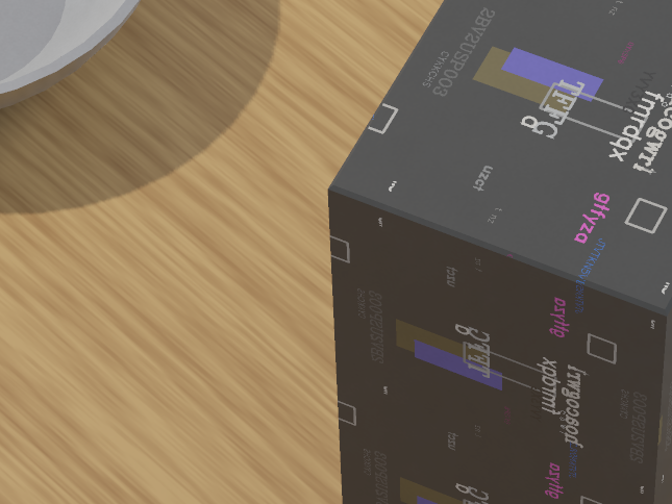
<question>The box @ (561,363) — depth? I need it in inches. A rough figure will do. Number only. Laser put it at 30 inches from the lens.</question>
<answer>30</answer>
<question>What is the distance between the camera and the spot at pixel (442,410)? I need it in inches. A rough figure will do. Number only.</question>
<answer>31</answer>
